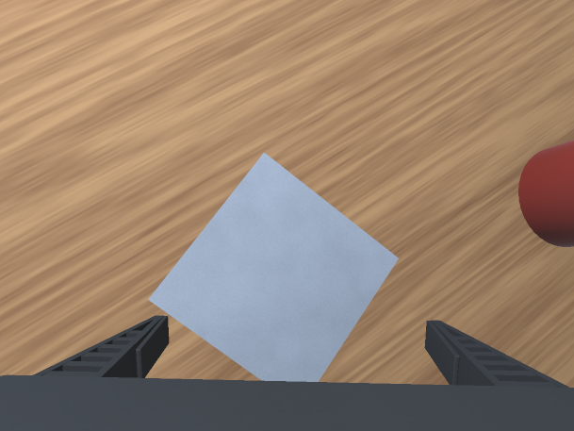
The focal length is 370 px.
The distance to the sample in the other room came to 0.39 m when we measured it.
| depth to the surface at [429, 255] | 0.222 m |
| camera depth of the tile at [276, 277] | 0.198 m |
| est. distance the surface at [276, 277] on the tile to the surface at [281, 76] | 0.114 m |
